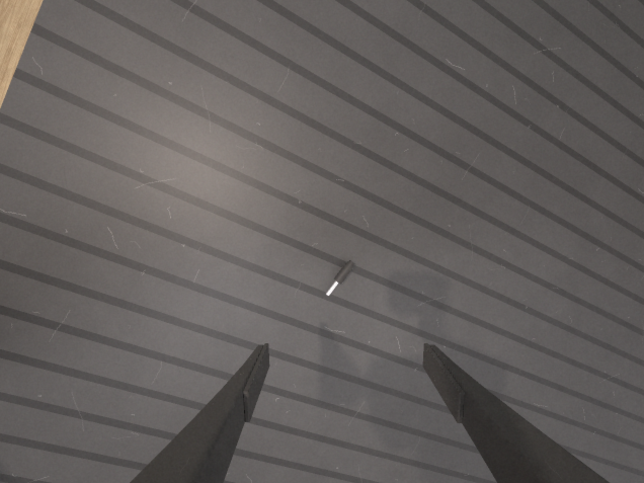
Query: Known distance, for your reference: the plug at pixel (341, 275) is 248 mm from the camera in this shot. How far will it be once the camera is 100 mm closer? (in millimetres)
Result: 148
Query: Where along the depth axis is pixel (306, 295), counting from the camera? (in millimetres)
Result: 254
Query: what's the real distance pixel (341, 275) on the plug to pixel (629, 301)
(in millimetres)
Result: 411
